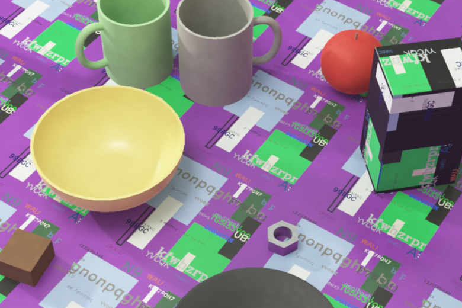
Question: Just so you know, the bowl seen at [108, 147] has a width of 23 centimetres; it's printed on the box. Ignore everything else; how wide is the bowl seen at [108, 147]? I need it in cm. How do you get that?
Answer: True size = 23.0 cm (from the question)
Answer: 23.0 cm
